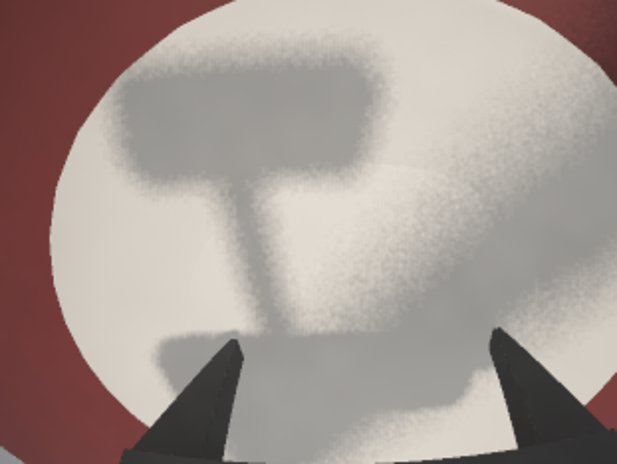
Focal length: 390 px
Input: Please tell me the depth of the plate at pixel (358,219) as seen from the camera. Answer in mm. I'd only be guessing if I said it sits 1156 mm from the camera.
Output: 124 mm
